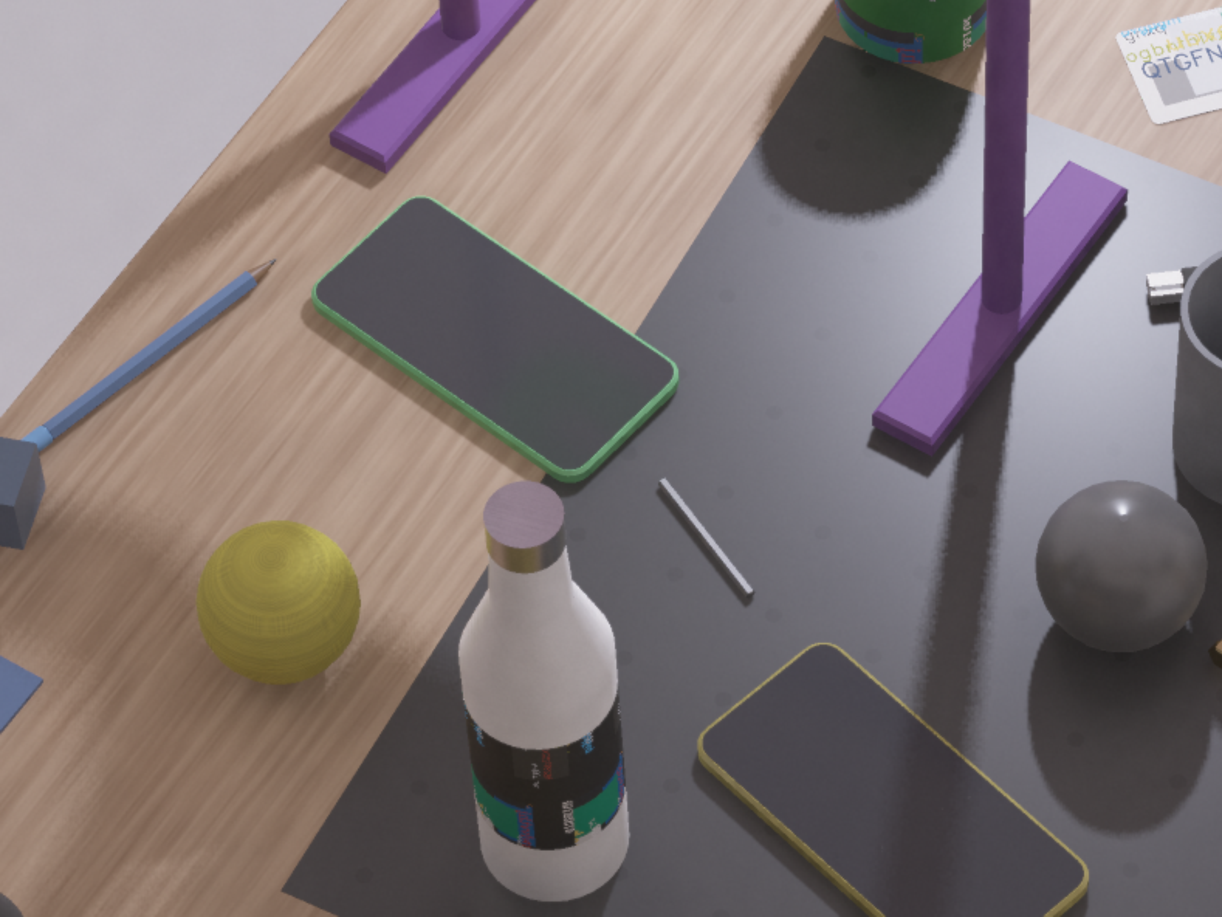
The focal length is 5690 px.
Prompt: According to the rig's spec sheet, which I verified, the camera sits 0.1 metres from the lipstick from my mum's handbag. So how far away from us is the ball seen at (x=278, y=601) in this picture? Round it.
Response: approx. 2.3 metres

